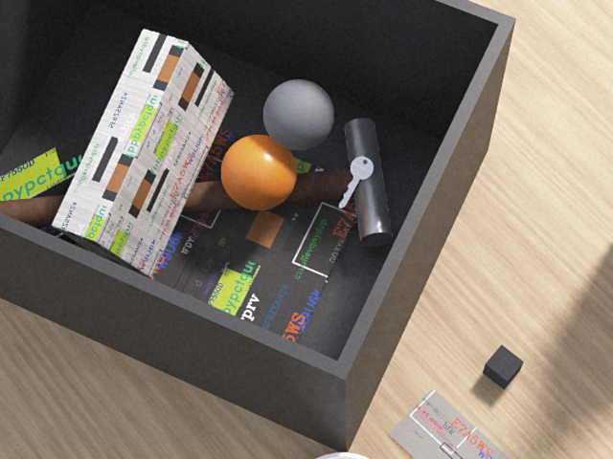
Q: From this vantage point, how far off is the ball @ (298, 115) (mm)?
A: 1050 mm
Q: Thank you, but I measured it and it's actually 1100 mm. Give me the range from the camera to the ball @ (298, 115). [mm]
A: 1100 mm
